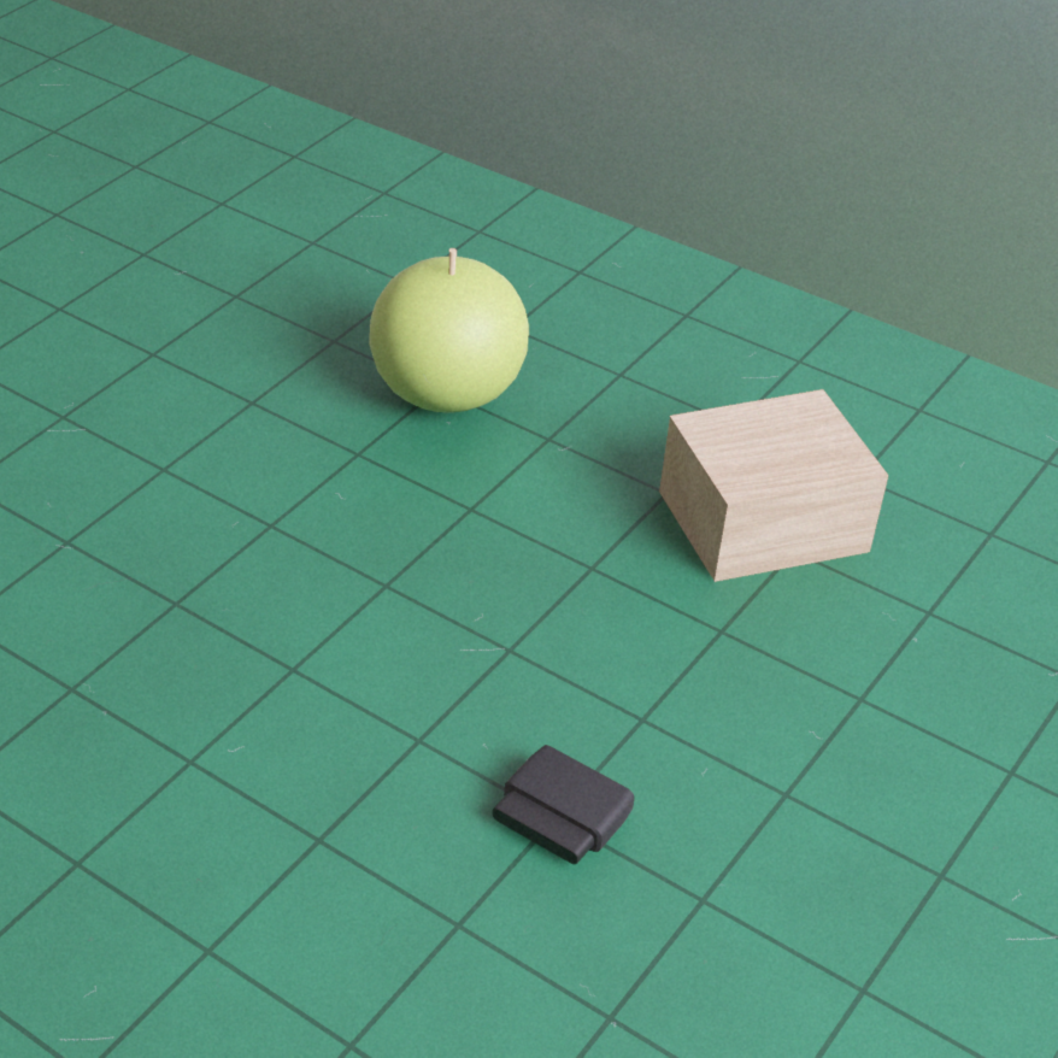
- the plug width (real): 36 mm.
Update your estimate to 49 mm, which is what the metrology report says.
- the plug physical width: 49 mm.
